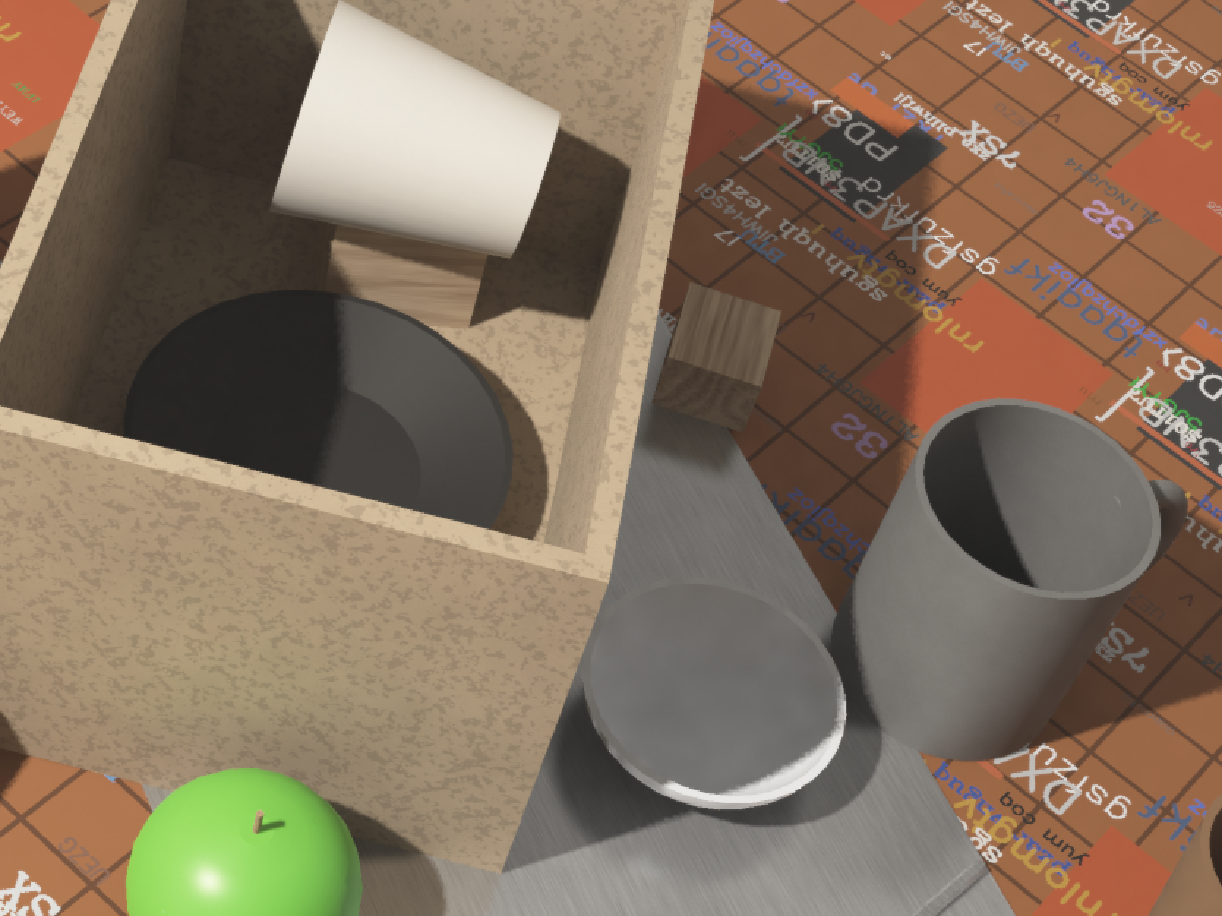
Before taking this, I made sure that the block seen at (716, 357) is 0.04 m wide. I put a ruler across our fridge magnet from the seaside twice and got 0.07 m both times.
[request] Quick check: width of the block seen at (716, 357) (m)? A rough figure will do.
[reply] 0.04 m.
